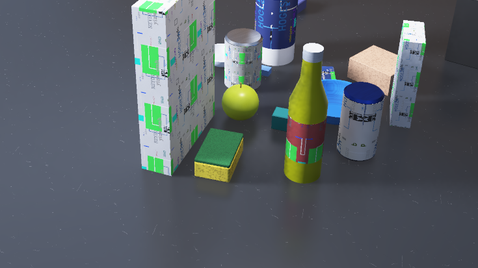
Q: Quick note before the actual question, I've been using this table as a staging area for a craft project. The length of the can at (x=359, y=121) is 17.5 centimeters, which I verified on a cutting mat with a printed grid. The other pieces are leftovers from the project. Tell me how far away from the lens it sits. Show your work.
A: Real span ≈ 17.5 cm, as given
Edges: (354, 160), (365, 82)
Apparent span = √((365 − 354)² + (160 − 82)²) = 79 px
Focal length ≈ 630 px
Depth = focal length × real span ÷ apparent span = 630 × 17.5 ÷ 79 = 139.6 cm
